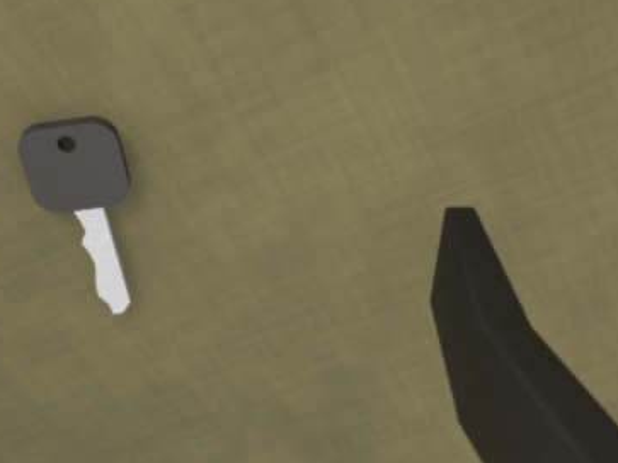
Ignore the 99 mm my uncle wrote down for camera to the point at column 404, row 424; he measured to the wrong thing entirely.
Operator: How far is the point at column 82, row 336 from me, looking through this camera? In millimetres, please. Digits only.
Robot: 223
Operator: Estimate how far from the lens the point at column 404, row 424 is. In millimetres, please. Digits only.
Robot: 250
